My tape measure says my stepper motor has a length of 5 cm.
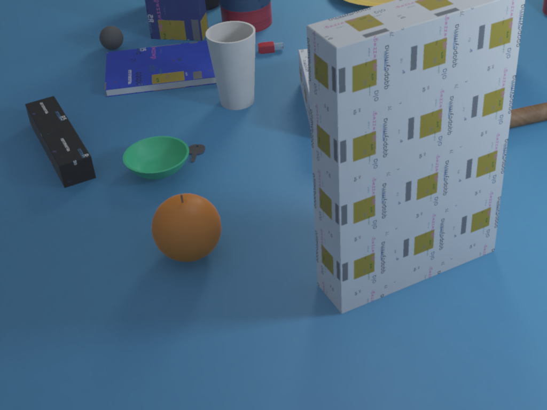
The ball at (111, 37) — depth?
about 141 cm
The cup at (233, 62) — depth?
about 120 cm
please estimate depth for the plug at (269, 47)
about 138 cm
